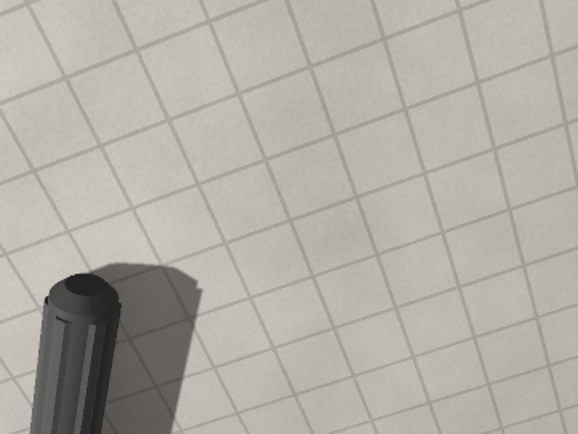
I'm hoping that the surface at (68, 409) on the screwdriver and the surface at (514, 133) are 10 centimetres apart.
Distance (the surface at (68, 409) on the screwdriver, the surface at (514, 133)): 12 centimetres
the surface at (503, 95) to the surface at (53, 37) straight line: 9 centimetres
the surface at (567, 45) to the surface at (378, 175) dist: 5 centimetres
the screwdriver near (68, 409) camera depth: 15 centimetres
